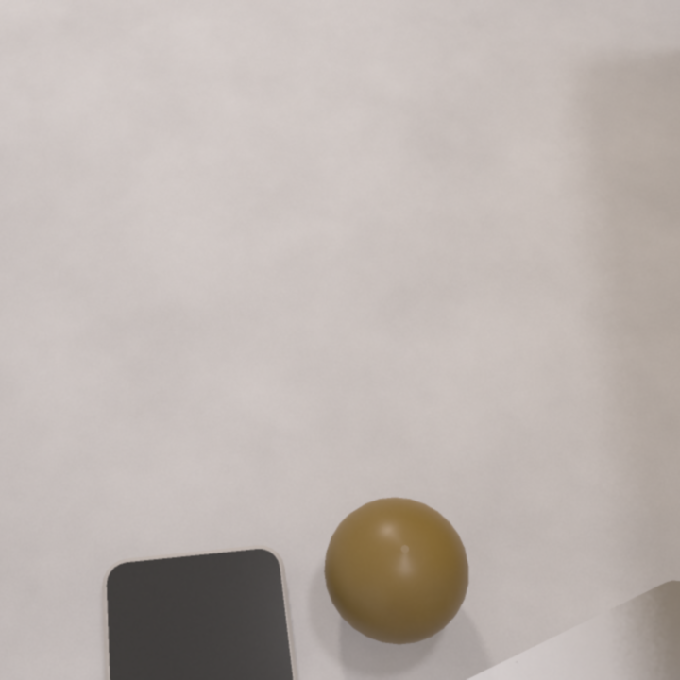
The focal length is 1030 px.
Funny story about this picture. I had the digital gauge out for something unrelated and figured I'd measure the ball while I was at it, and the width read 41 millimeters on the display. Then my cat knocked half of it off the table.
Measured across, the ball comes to 41 millimeters.
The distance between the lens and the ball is 284 millimeters.
